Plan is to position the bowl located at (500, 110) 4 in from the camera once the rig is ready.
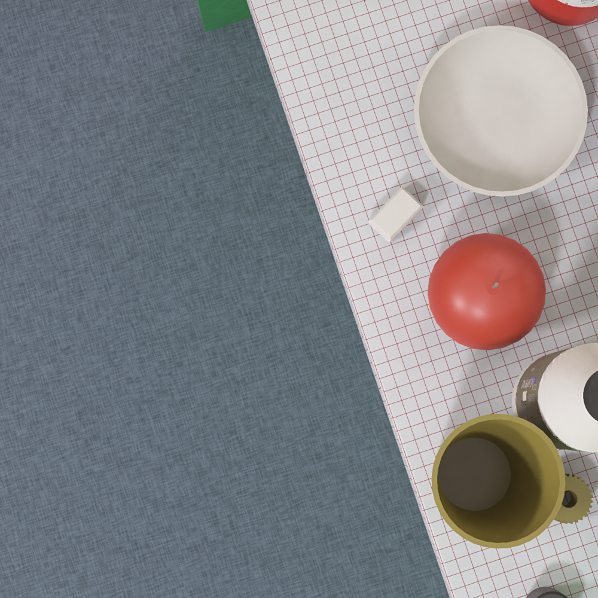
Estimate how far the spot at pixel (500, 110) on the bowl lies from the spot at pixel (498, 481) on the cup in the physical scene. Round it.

~9 in.

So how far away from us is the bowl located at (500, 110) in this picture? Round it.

~34 in.

